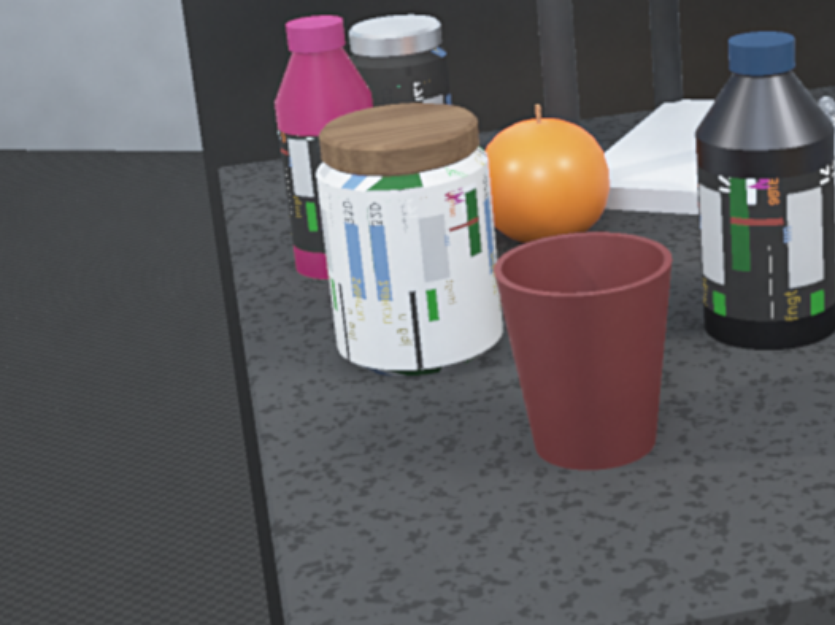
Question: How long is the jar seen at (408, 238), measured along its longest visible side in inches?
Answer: roughly 5 in

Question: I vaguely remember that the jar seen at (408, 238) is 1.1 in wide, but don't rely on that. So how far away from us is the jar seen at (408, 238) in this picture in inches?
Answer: roughly 30.2 in

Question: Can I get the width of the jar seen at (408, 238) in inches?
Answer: roughly 3 in

